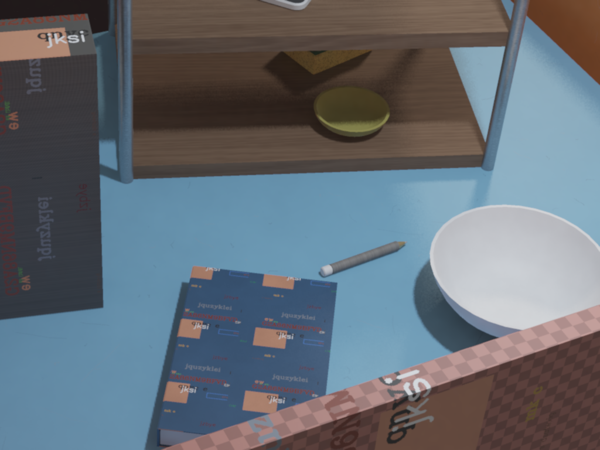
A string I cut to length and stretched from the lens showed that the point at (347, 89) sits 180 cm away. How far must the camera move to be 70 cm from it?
110 cm
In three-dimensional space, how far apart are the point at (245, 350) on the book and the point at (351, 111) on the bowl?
44.5 cm
